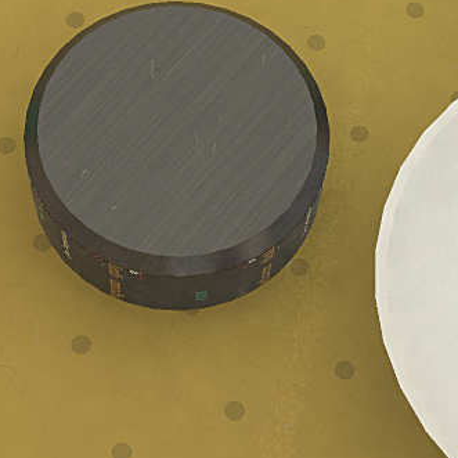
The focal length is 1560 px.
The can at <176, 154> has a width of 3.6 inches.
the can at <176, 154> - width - 3.6 inches
